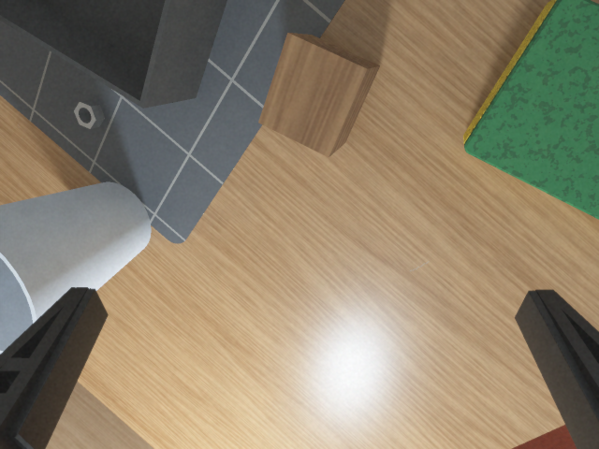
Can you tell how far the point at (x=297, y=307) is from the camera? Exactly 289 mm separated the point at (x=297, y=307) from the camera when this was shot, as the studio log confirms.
289 mm

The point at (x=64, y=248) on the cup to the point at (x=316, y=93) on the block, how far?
164 mm

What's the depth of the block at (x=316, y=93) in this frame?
191 mm

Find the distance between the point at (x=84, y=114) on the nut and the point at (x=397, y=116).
212 mm

